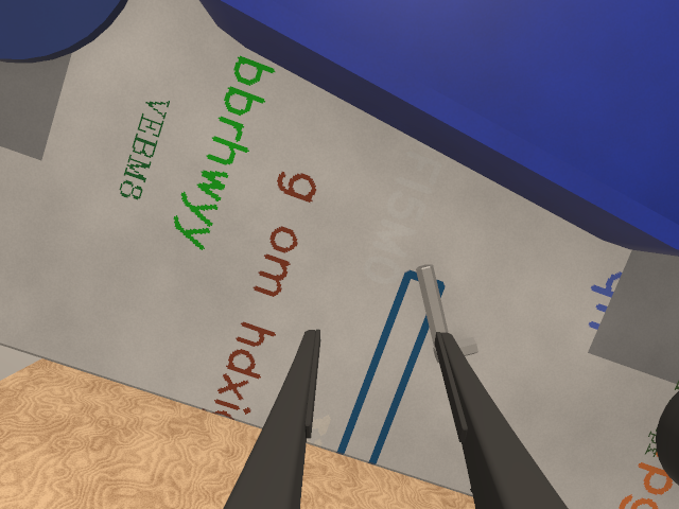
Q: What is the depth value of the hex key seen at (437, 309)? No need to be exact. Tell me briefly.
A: Maybe 16 cm.
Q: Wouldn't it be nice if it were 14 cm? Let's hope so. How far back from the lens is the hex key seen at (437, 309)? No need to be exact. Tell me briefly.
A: Close to 16 cm.
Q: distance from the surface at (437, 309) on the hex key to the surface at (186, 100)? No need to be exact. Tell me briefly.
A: Estimated: 12 cm.
